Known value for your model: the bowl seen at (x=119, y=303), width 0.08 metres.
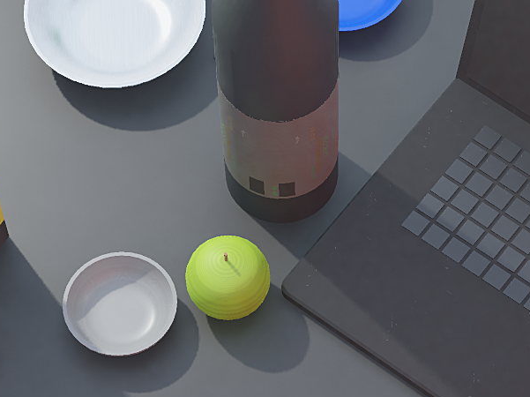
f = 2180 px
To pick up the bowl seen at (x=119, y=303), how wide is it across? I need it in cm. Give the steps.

Real span ≈ 8.0 cm (given)
No estimate is needed, so the answer is 8.0 cm.
